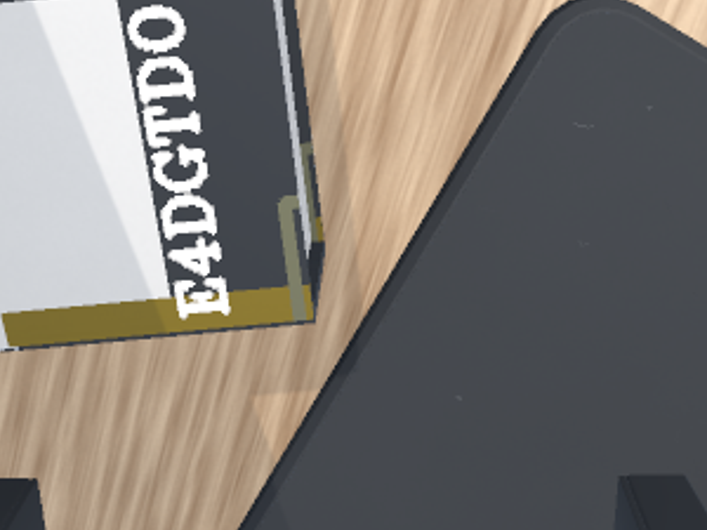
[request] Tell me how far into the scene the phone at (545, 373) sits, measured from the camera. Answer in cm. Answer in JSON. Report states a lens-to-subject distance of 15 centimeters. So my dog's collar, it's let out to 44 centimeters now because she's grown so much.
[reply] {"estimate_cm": 15}
